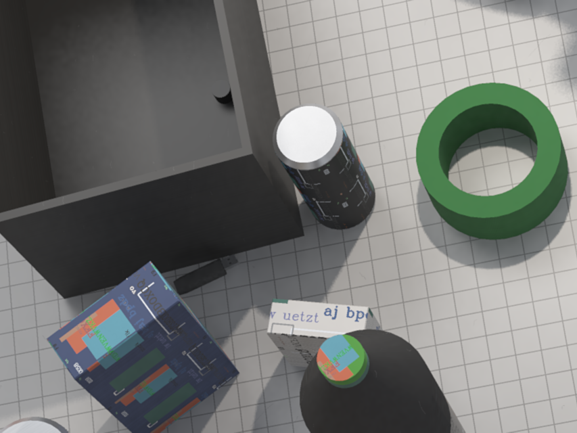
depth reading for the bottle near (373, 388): 4.6 ft
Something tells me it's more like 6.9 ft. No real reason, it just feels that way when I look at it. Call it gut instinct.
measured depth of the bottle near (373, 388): 4.6 ft
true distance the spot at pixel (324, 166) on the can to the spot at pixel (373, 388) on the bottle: 0.9 ft
